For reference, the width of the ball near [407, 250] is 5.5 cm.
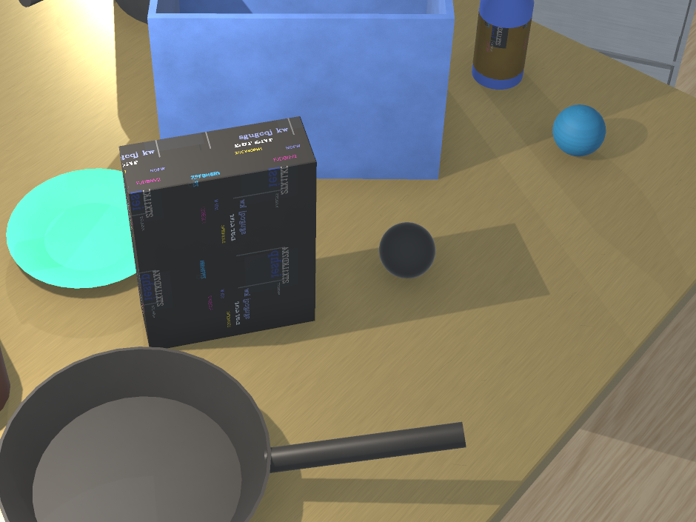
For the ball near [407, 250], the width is 5.5 cm.
